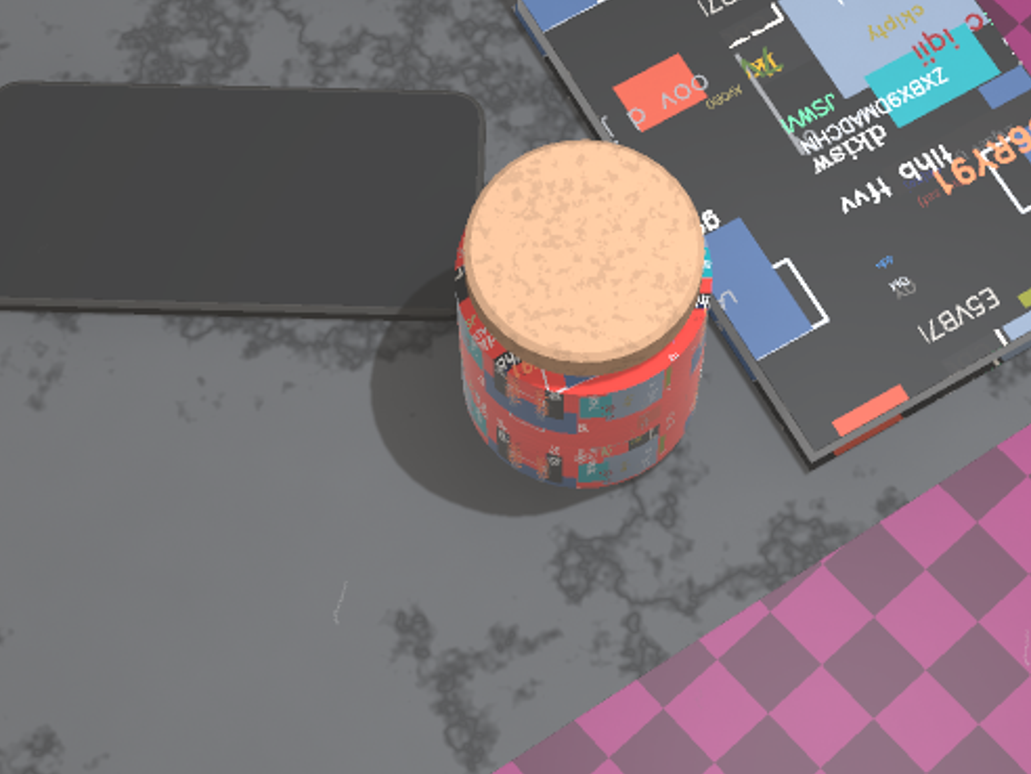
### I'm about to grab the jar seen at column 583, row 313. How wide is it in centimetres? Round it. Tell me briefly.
7 centimetres

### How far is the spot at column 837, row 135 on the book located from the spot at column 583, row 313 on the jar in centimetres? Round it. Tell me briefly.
Somewhere around 15 centimetres.

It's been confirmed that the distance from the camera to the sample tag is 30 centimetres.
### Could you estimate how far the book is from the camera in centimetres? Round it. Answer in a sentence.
That's 98 centimetres.

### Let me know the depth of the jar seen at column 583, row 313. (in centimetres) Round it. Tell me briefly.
Depth: 86 centimetres.

